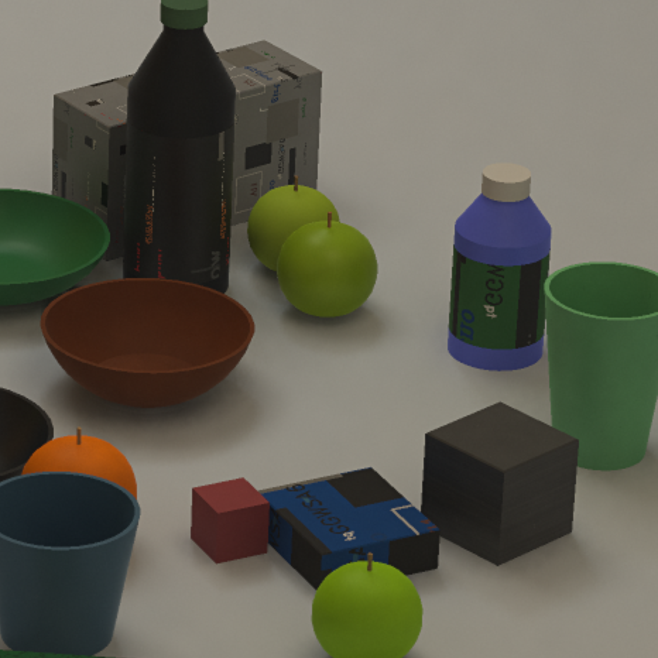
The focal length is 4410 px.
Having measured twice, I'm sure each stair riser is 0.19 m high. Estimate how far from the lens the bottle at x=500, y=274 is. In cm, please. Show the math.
Physical size ≈ 5.9 cm
Edge pixels: (452, 263), (548, 270)
Apparent size = √((548 − 452)² + (270 − 263)²) = 96 px
Distance from the camera = focal length × physical size / apparent size = 4410 × 5.9 / 96 = 271.0 cm
